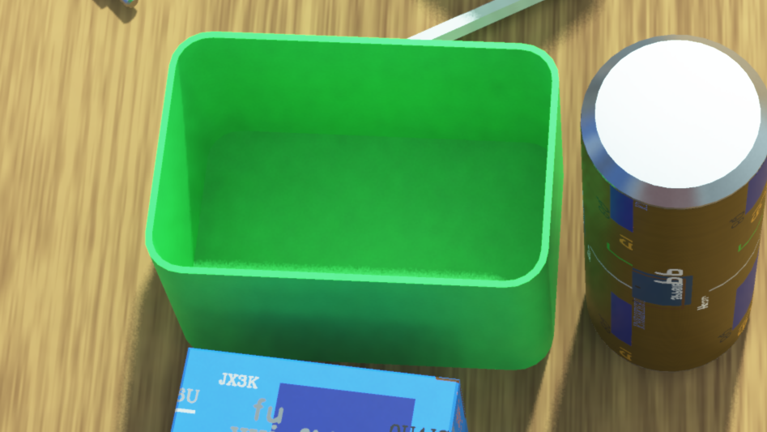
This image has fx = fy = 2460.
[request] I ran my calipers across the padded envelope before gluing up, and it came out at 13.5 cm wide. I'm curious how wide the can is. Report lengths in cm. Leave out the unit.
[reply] 5.1
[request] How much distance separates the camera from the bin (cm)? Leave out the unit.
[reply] 80.7
